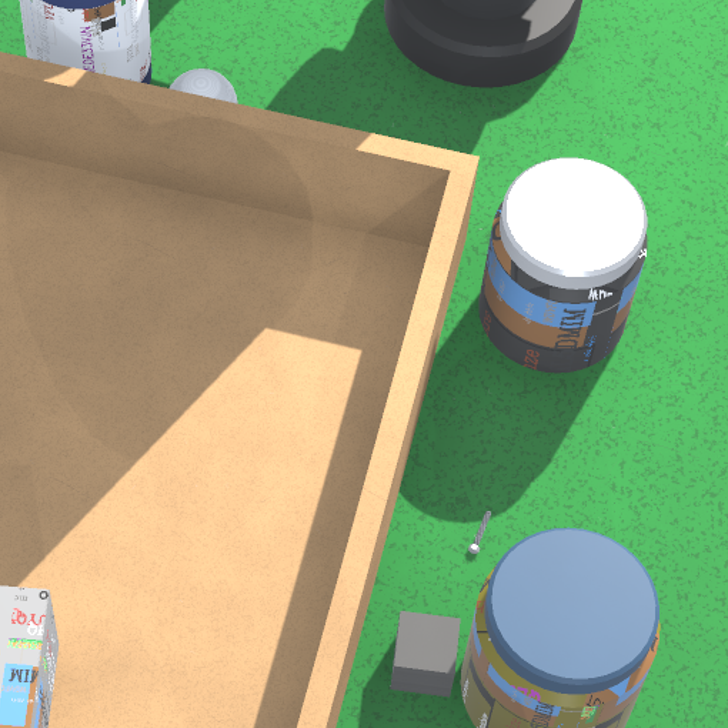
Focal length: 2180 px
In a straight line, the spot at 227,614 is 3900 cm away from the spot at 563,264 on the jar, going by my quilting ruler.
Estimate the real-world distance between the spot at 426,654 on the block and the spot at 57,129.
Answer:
35.5 cm
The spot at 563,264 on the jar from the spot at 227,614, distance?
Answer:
About 23.6 cm, going by the photo. Is 3900 cm a typo?
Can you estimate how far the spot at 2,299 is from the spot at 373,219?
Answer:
20.2 cm
